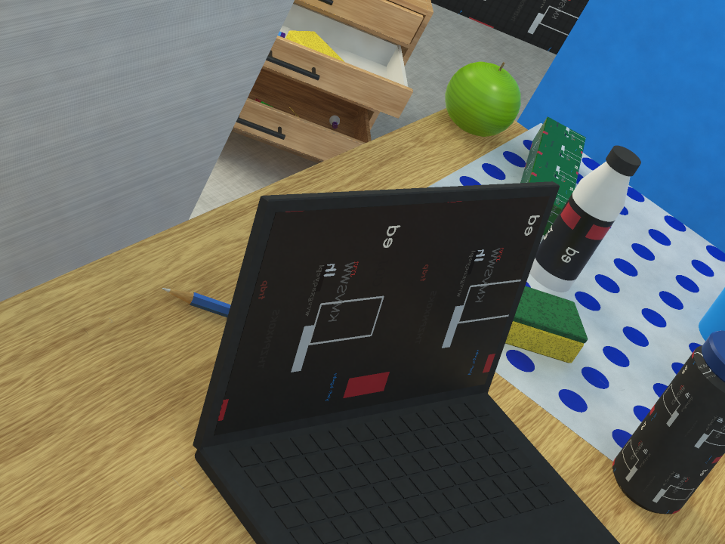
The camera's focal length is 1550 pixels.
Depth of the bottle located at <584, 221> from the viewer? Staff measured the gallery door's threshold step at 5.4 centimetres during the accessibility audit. around 144.2 centimetres
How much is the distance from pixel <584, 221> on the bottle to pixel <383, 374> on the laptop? around 36.4 centimetres
